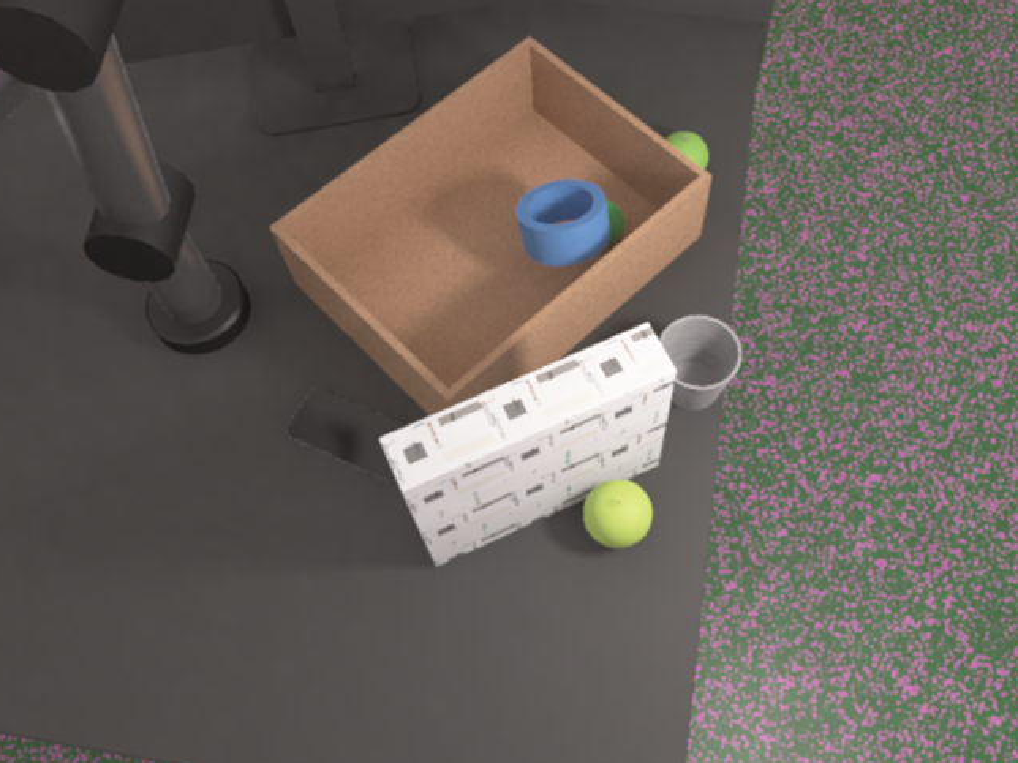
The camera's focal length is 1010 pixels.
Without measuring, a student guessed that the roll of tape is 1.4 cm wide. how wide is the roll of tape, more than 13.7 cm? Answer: nope
